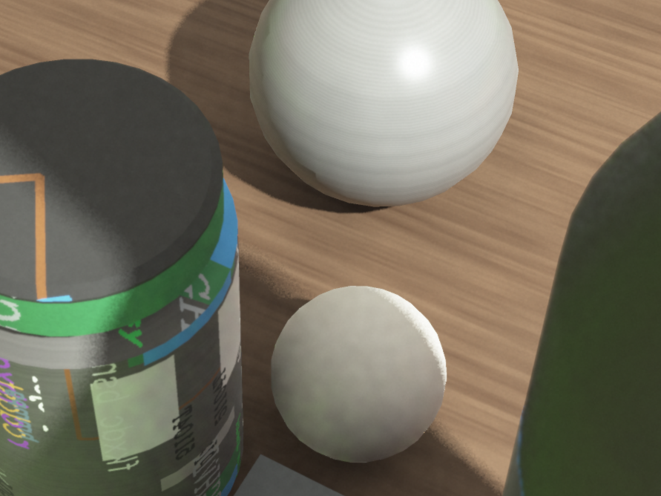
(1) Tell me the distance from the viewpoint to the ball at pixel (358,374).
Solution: The camera is 35.9 cm from the ball at pixel (358,374).
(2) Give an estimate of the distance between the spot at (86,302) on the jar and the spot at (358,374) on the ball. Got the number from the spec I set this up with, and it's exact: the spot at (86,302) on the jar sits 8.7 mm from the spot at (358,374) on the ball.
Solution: Roughly 8.7 cm. The 8.7 mm figure must have the wrong number or unit.
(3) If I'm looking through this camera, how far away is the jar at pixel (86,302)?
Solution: Its depth is about 28.9 cm.
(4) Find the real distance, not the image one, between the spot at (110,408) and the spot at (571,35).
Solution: About 21.2 cm.
